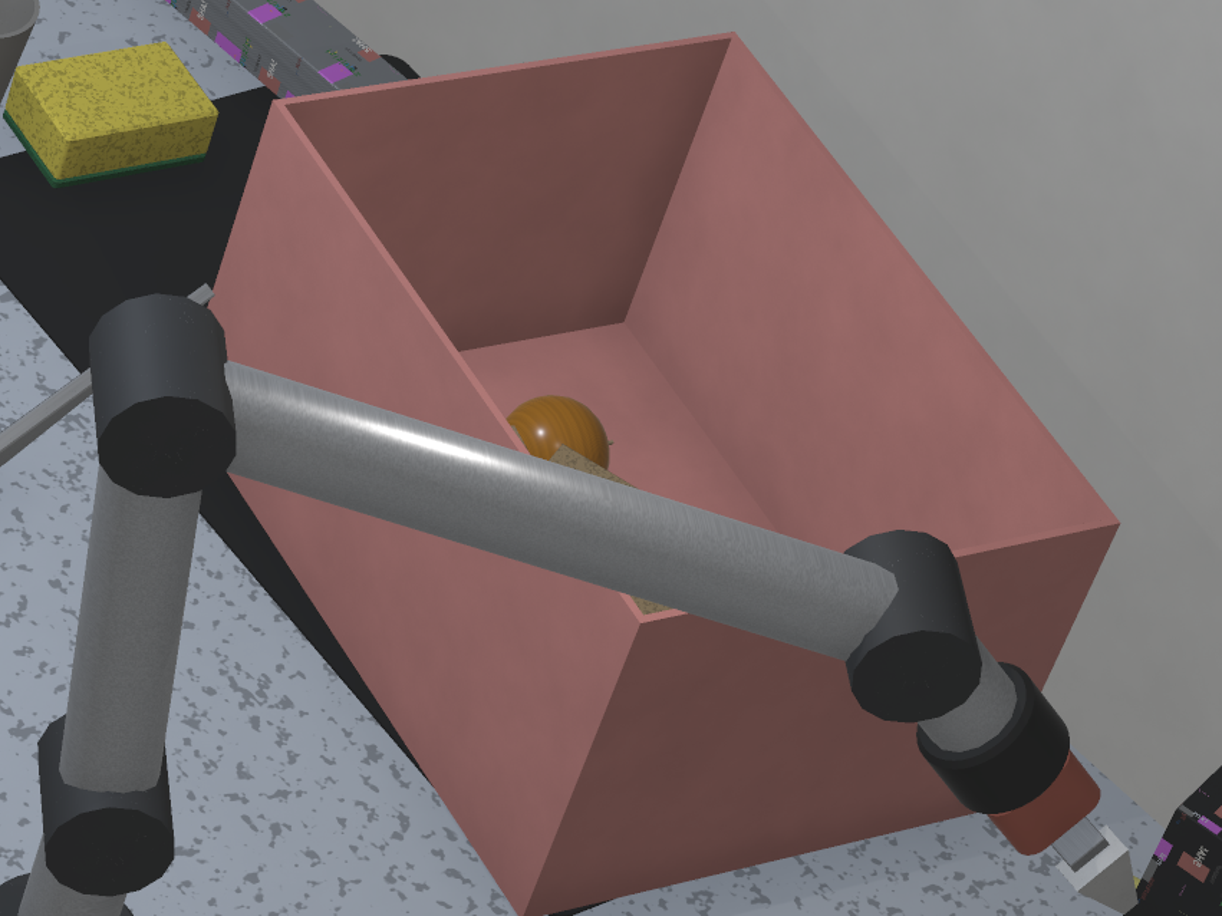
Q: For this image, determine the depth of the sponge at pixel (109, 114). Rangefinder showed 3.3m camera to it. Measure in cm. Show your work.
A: Depth = 330.0 cm (as stated)
So the depth is 330.0 cm.
